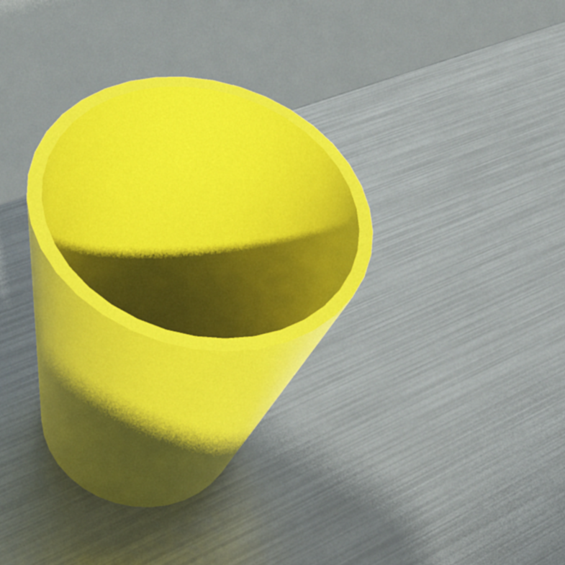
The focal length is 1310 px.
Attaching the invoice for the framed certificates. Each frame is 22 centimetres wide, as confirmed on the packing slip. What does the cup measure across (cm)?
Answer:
7 centimetres
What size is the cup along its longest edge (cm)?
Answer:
10 centimetres
